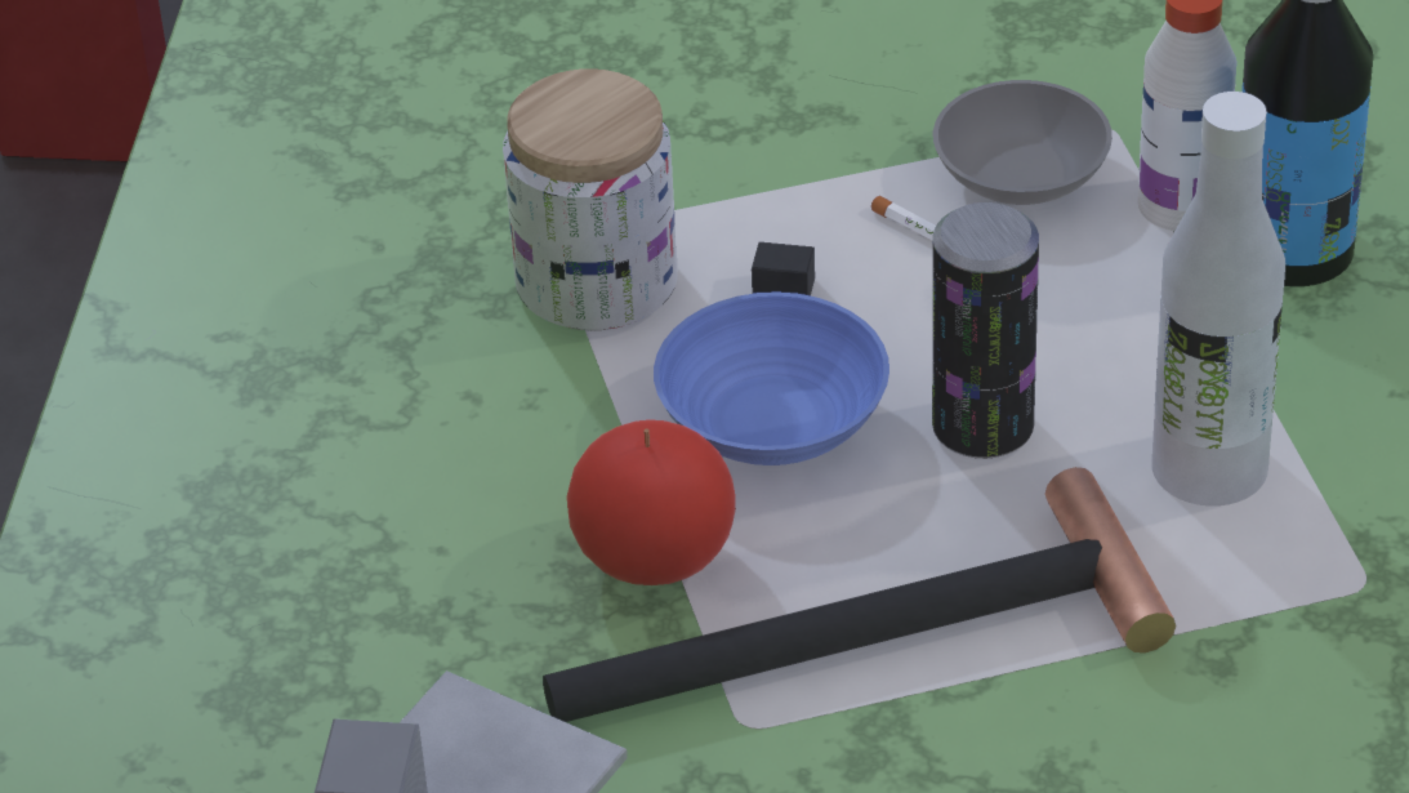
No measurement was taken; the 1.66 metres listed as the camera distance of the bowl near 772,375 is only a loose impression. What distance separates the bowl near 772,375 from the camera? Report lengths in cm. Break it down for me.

Physical size ≈ 12.1 cm
Opposite edges: (654, 379), (887, 379)
Size in pixels = 887 - 654 = 233 px
Focal length ≈ 3980 px
Distance from the camera = focal length × physical size / size in pixels = 3980 × 12.1 / 233 = 206.7 cm
